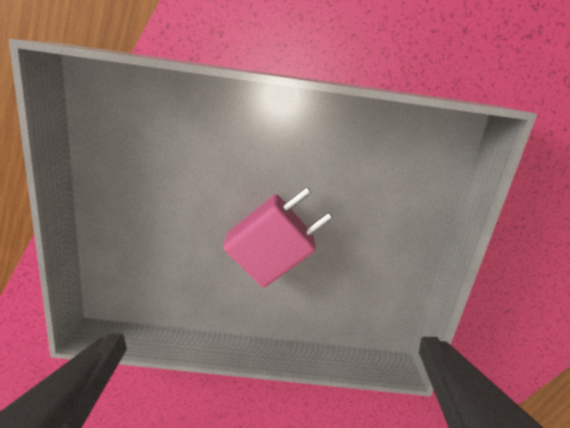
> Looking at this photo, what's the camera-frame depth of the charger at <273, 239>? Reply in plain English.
About 198 millimetres from the camera.
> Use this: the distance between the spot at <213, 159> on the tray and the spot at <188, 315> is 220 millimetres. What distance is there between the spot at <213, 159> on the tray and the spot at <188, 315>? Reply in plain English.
That's given as 220 millimetres.
